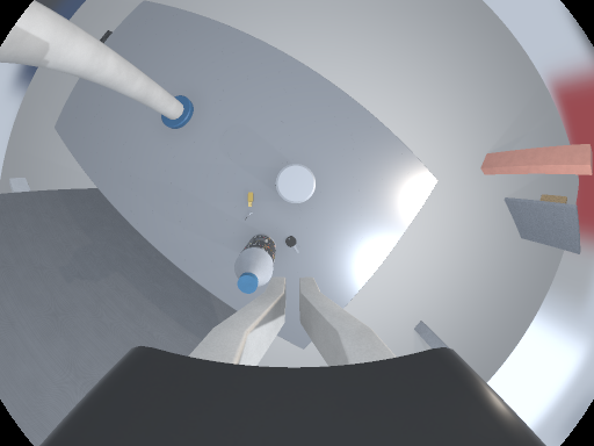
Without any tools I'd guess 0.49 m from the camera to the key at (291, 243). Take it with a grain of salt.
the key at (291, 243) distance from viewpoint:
0.51 m
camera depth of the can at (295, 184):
0.39 m
